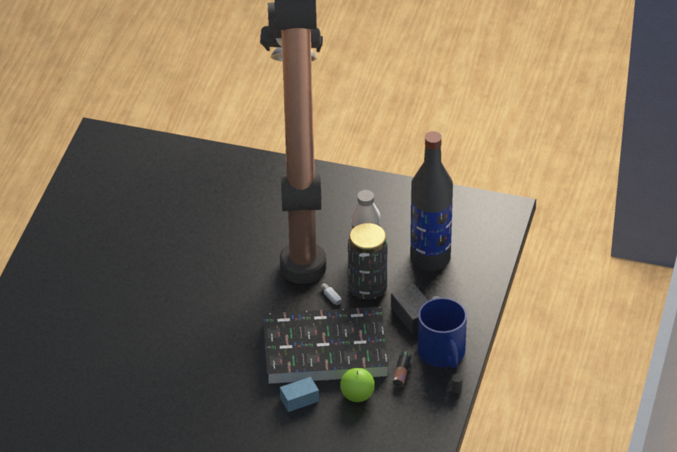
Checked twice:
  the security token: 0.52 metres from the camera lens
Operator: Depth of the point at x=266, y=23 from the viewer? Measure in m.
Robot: around 6.38 metres
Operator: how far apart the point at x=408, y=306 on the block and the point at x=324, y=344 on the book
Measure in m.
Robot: around 0.17 metres
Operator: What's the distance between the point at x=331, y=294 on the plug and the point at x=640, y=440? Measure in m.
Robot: around 1.03 metres
